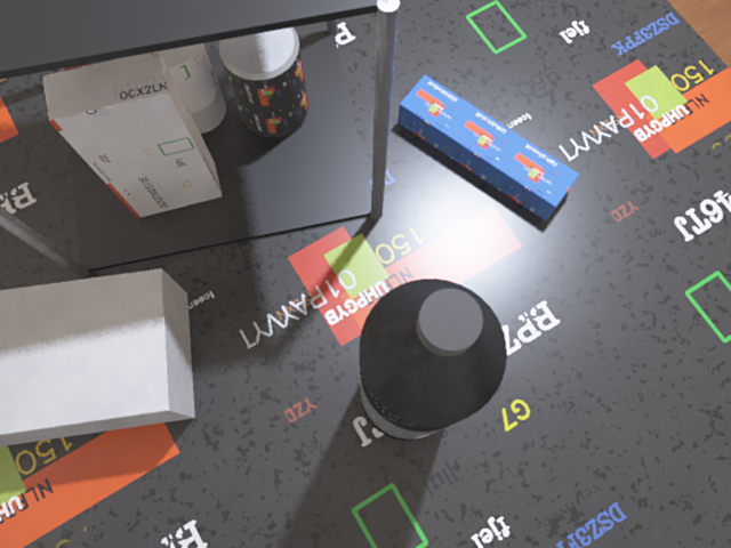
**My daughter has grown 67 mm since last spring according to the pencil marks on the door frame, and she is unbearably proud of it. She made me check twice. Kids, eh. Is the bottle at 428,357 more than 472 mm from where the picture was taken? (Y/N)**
N.

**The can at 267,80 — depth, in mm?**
562 mm.

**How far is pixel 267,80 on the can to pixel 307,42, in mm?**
162 mm.

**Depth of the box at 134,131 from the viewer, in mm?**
495 mm.

